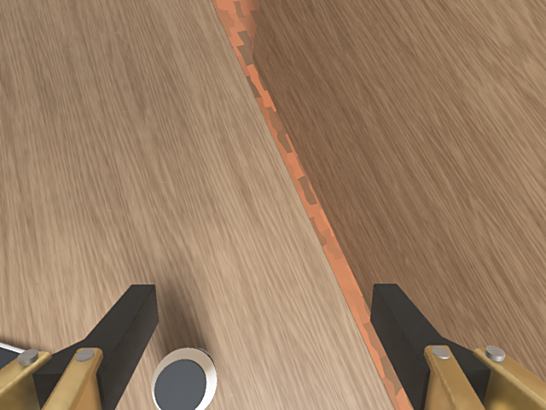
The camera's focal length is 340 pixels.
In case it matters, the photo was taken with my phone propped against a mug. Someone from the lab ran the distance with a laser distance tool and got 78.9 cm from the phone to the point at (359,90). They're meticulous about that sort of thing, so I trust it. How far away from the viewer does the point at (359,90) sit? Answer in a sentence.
The point at (359,90) has a depth from the camera of 78.9 cm.
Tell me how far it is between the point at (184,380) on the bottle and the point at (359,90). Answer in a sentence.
In the real scene, the point at (184,380) on the bottle and the point at (359,90) are separated by 73.9 cm, point to point.
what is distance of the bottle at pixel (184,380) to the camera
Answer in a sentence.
The bottle at pixel (184,380) has a depth from the camera of 20.2 cm.
